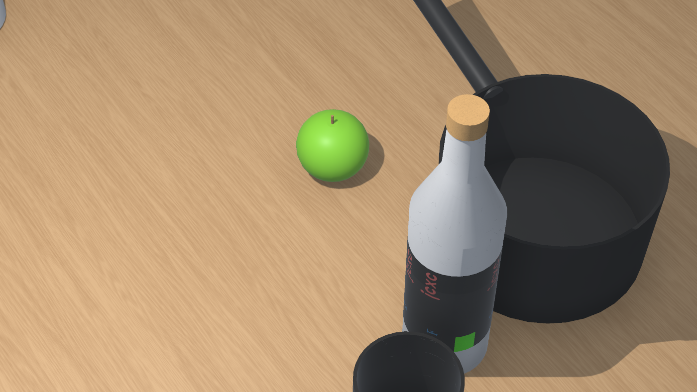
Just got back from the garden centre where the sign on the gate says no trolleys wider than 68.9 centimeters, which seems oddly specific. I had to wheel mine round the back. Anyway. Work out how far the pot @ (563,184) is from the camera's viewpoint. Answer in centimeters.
130.6
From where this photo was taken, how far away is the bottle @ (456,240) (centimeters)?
102.8
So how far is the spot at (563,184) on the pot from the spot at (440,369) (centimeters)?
27.7
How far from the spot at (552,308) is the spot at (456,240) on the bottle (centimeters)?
20.1
